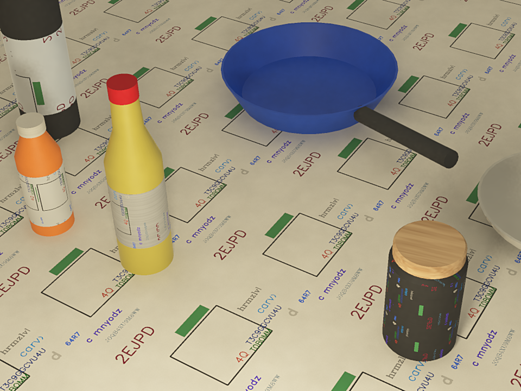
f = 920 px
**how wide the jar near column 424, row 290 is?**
Probably around 72 millimetres.

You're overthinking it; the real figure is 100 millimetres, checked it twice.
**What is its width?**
It's 100 millimetres.

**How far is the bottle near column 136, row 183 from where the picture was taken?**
It's 1298 millimetres away.

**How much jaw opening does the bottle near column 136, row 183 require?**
81 millimetres

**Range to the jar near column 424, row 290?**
1170 millimetres from the camera.

